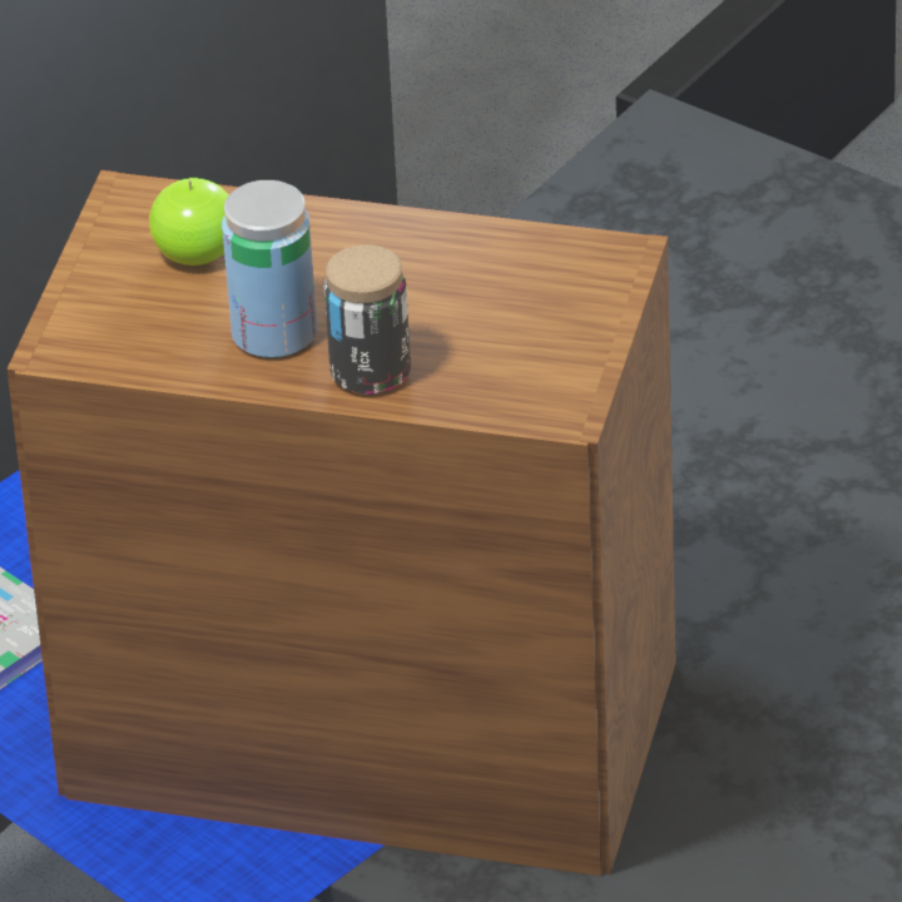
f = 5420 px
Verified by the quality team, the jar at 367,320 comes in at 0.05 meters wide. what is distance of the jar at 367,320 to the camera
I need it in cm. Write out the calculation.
True size = 5.0 cm (your figure)
Edge pixels: (326, 321), (407, 317)
Apparent size = √((407 - 326)² + (321 - 317)²) = 81 px
Distance from the camera = focal length × true size / apparent size = 5420 × 5.0 / 81 = 334.6 cm
